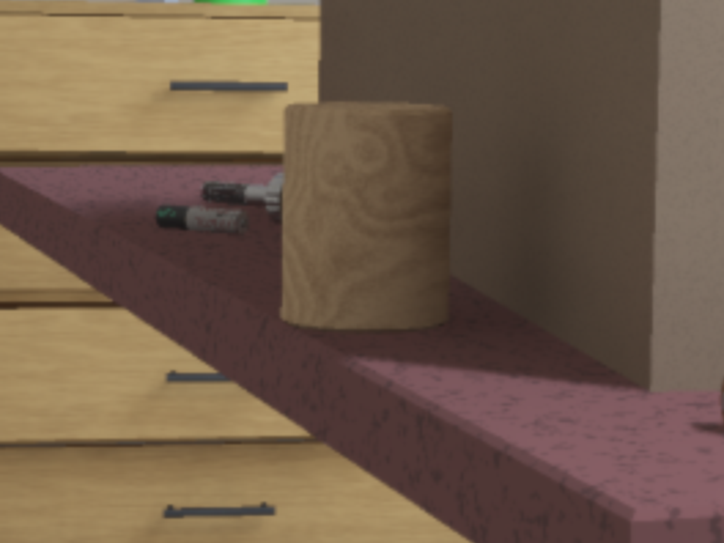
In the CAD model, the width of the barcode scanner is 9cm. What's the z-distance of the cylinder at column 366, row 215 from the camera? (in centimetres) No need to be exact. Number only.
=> 72
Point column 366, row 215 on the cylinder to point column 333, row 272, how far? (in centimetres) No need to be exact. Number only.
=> 2
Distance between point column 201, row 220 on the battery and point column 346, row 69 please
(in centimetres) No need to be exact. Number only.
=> 14
